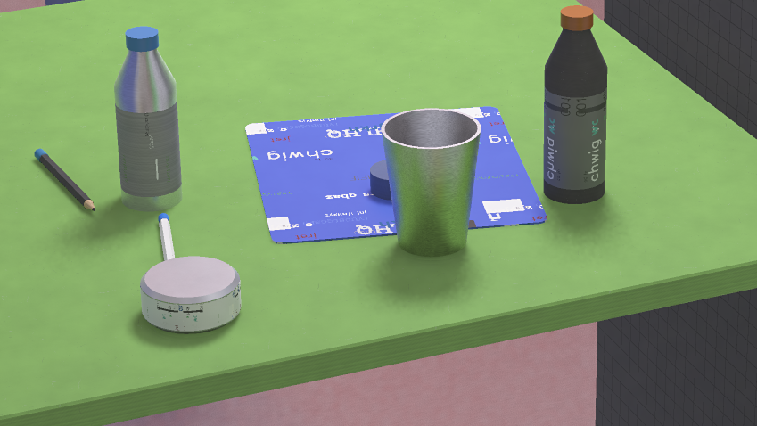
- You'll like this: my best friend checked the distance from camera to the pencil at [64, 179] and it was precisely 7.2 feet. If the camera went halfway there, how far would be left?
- 3.6 feet
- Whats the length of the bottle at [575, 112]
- 0.5 feet
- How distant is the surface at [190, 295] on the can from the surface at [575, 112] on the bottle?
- 1.2 feet
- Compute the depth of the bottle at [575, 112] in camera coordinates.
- 7 feet
